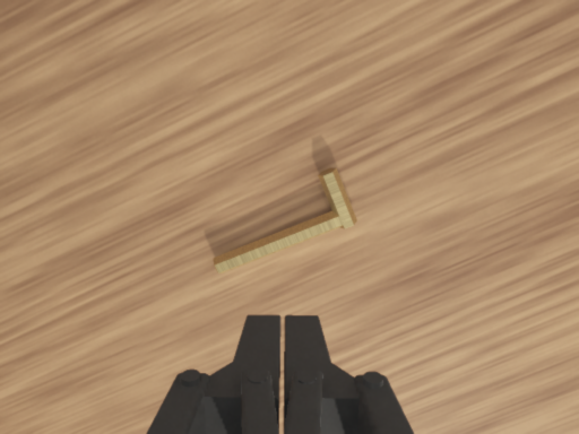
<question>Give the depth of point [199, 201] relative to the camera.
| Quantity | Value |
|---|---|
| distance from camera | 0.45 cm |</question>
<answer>I think there's been a mix-up: it looks like 24 cm, not 0.45 cm.</answer>
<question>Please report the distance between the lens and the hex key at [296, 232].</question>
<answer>23.8 cm</answer>
